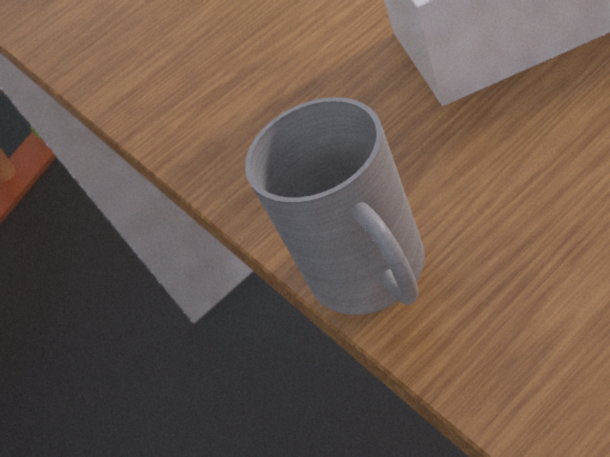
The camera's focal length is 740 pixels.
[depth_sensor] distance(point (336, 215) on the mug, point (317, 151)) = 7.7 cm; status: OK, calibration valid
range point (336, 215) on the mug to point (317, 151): 7.7 cm
